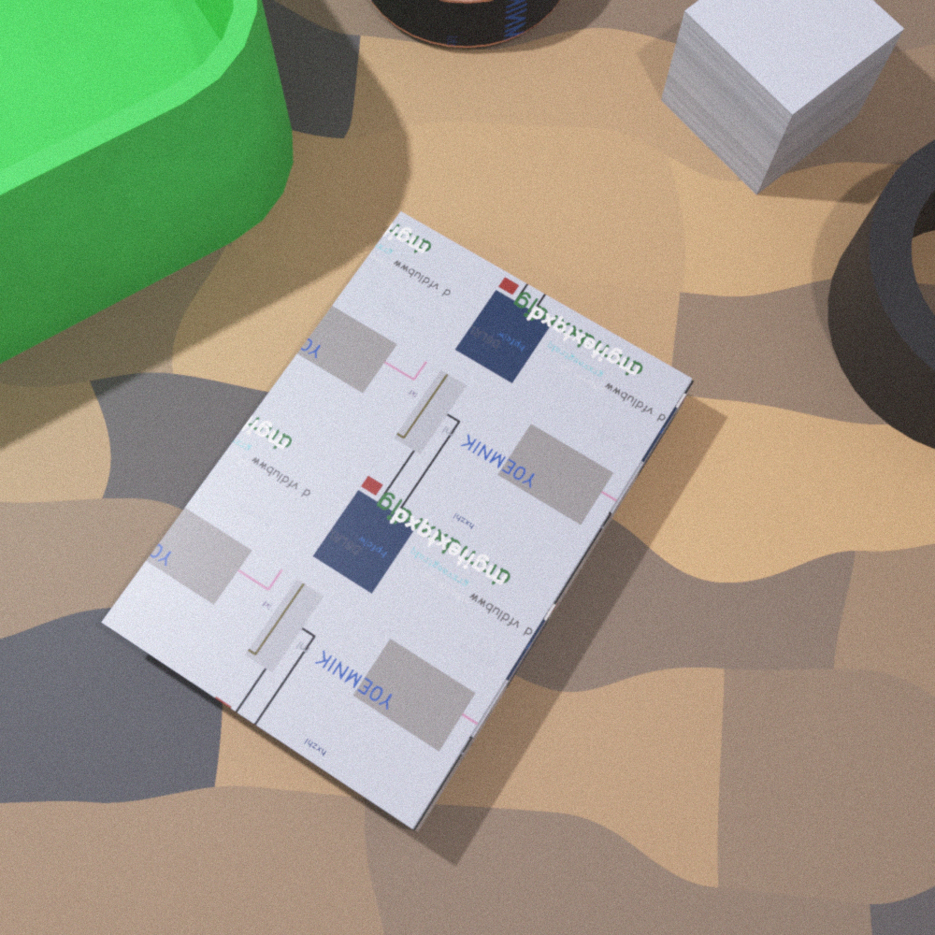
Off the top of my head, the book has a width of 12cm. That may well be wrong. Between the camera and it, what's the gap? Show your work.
Real size ≈ 11.8 cm
Edges: (257, 407), (556, 606)
Apparent size = √((556 − 257)² + (606 − 407)²) = 359 px
Focal length ≈ 1240 px
Distance = focal length × real size ÷ apparent size = 1240 × 11.8 ÷ 359 = 40.8 cm
